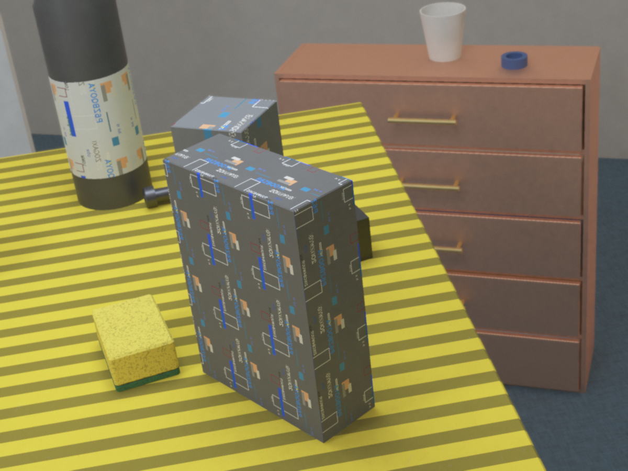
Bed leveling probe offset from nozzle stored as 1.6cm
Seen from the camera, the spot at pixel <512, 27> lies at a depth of 323.3cm.
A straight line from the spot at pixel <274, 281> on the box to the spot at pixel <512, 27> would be 259.1cm long.
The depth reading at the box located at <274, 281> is 80.2cm.
